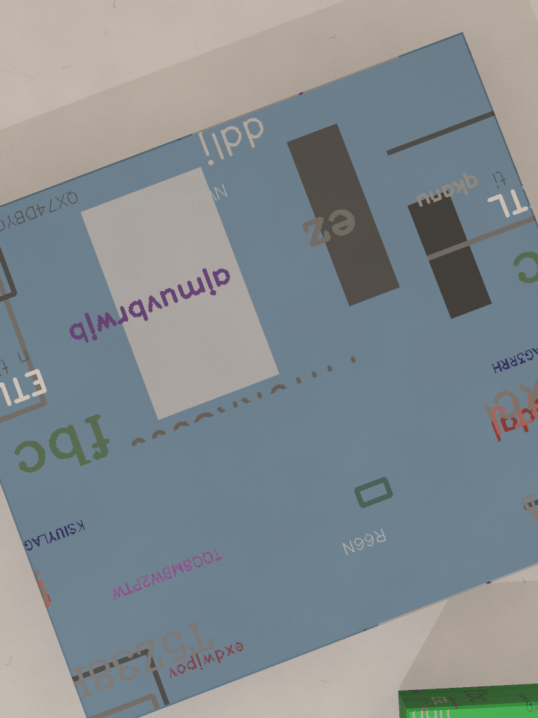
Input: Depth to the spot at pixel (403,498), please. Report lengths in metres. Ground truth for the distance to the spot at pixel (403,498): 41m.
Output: It looks closer to 0.403m, so I'd double-check that 41m.
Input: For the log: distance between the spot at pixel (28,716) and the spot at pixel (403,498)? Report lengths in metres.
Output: around 0.149m
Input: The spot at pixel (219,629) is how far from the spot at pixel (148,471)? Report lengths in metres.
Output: around 0.056m
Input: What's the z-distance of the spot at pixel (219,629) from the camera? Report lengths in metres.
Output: around 0.401m
